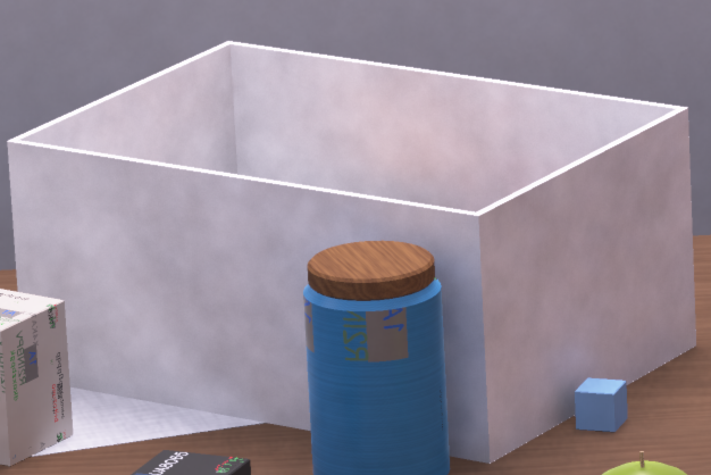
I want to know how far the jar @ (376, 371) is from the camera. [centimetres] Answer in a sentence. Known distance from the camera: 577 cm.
The jar @ (376, 371) has a depth from the camera of 577 cm.

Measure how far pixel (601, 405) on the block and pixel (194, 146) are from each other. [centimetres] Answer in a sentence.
As the crow flies, pixel (601, 405) on the block to pixel (194, 146) is 60 cm.

